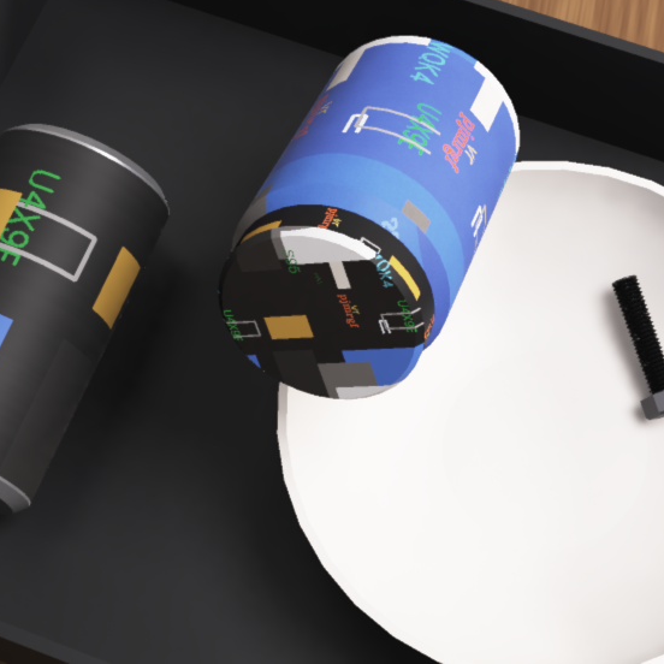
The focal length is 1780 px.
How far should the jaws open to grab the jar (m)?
0.064 m.
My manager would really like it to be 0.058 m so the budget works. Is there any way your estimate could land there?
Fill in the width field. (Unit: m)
0.064 m.
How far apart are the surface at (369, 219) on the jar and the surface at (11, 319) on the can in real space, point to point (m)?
0.15 m.
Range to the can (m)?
0.583 m.
